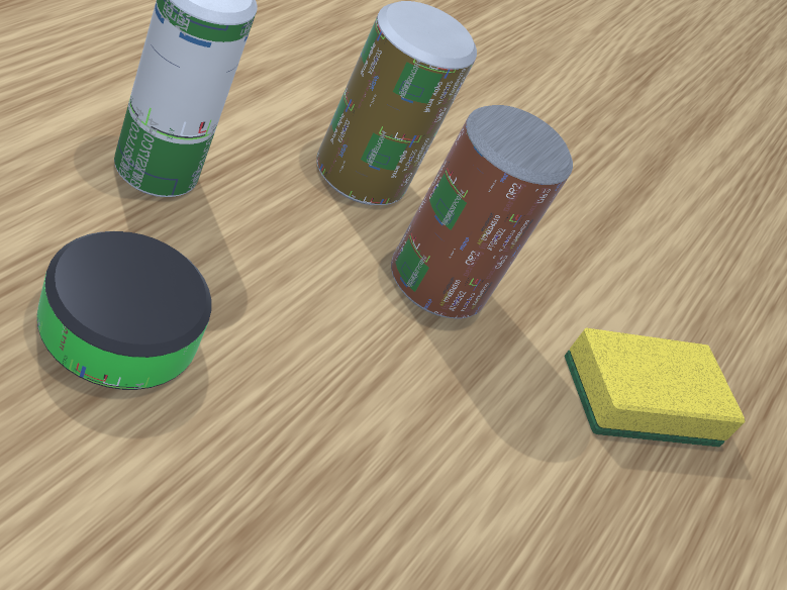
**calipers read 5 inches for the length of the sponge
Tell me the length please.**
5 inches

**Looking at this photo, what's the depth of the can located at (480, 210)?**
30 inches

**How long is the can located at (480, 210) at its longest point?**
7 inches

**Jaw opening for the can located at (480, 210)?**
3 inches

